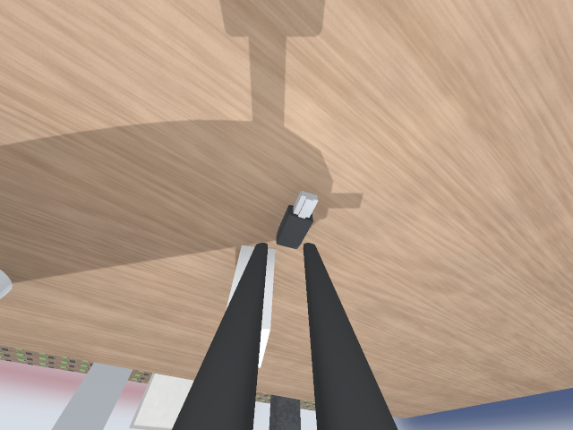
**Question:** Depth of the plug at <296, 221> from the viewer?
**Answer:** Approximately 138 mm

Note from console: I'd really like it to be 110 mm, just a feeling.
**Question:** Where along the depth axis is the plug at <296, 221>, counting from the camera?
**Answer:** Approximately 138 mm

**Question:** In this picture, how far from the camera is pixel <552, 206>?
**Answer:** Approximately 146 mm

